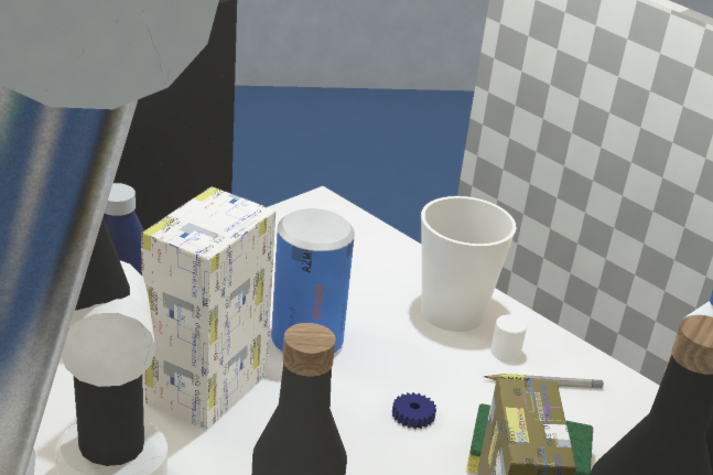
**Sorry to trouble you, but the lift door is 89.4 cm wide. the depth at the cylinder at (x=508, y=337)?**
approx. 106.9 cm

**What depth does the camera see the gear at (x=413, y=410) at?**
approx. 99.6 cm

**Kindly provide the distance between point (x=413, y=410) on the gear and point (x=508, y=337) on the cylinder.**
approx. 13.1 cm

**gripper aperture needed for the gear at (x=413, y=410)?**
approx. 3.7 cm

